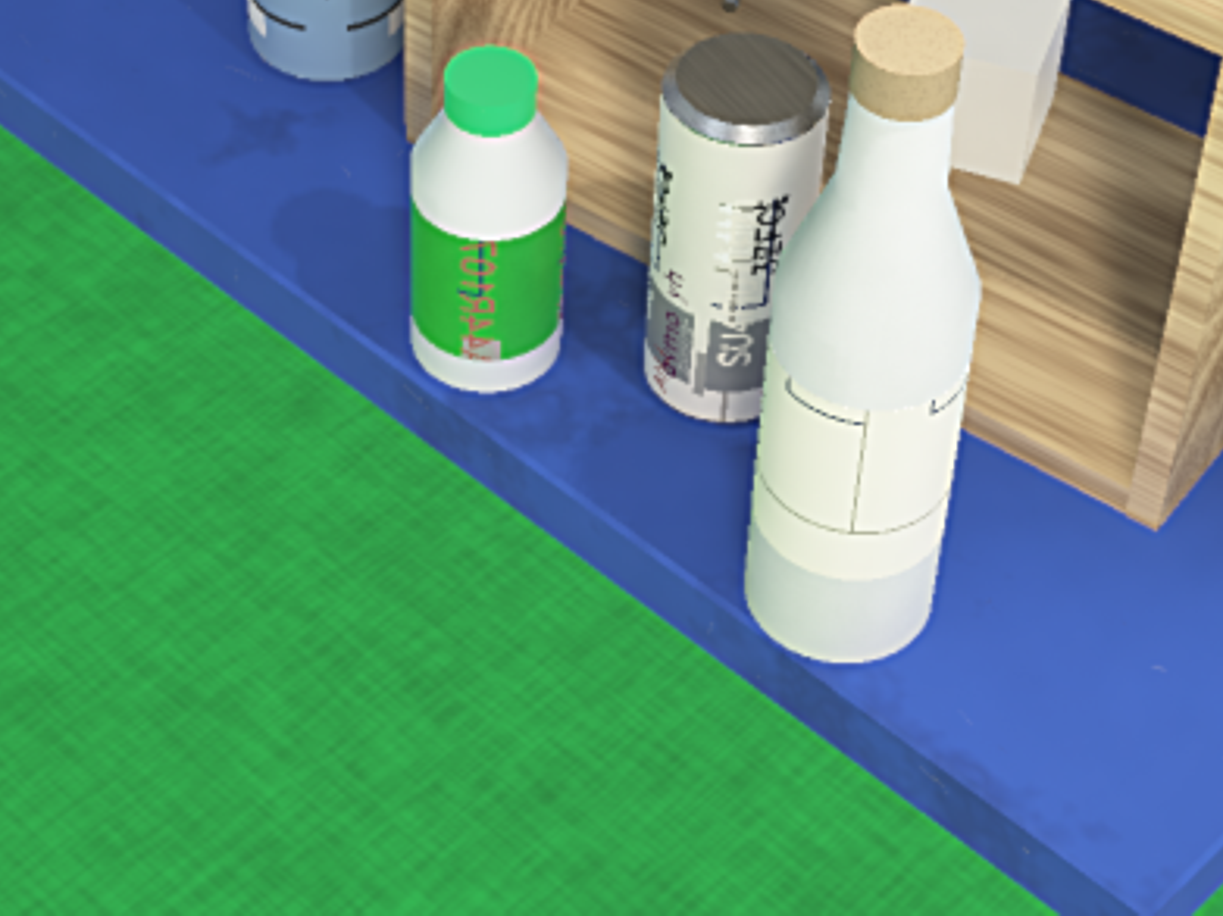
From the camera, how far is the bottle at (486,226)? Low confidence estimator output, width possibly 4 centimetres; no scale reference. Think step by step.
Physical size ≈ 5.0 cm
Edge pixels: (411, 218), (564, 218)
Size in the image = 564 − 411 = 153 px
Focal length ≈ 3320 px
Depth = focal length × physical size / size in the image = 3320 × 5.0 / 153 = 108.5 cm
